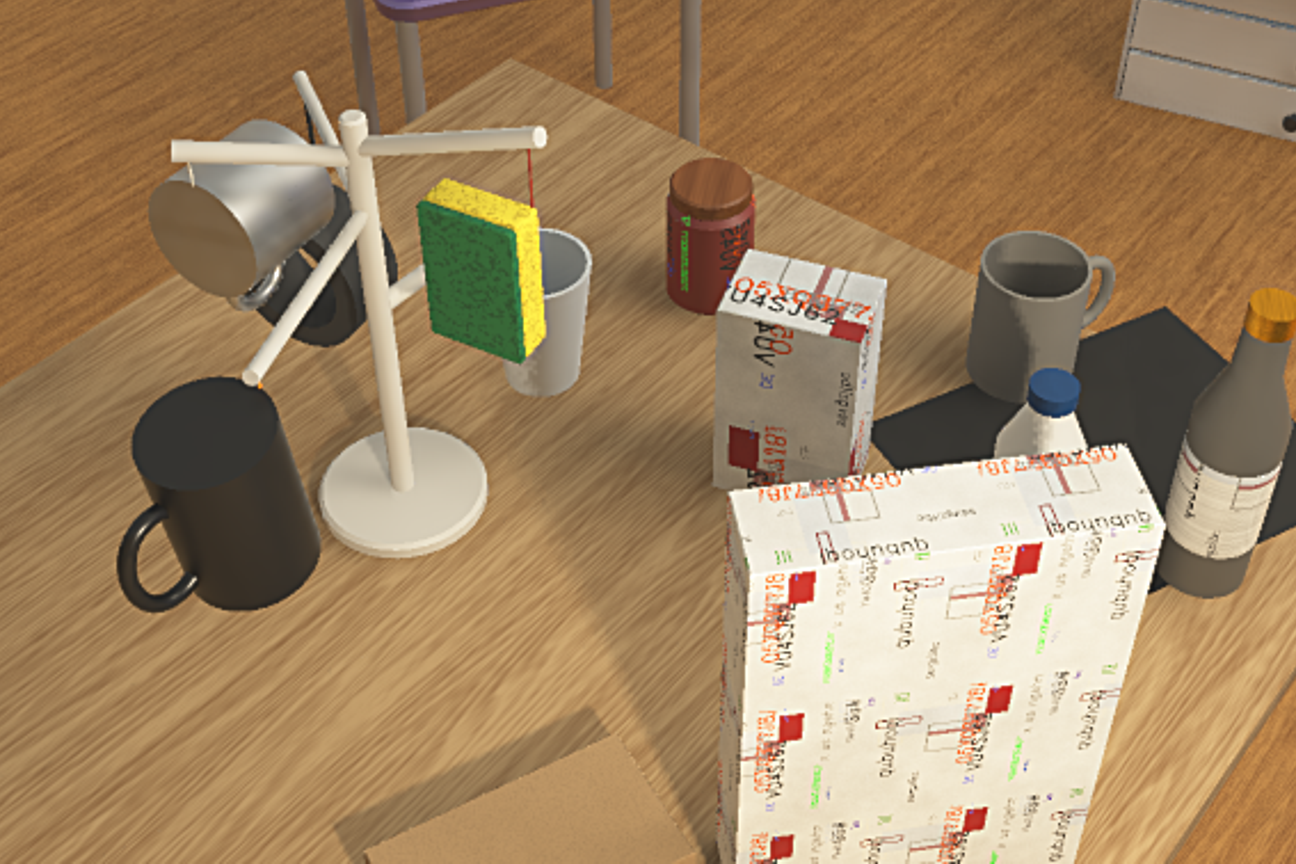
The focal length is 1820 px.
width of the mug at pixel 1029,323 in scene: 7.9 cm
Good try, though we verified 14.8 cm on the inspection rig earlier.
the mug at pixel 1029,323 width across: 14.8 cm
